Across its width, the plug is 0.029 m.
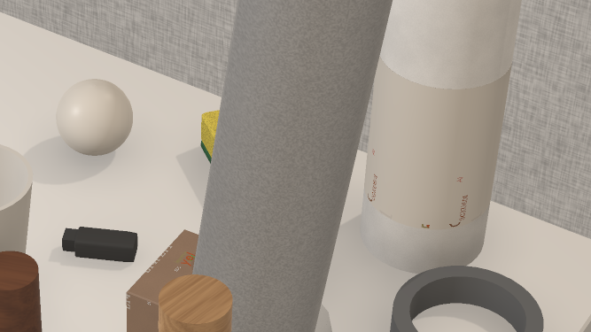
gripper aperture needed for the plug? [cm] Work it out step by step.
True span = 2.9 cm (as stated)
There's nothing to calculate: the width is 2.9 cm.
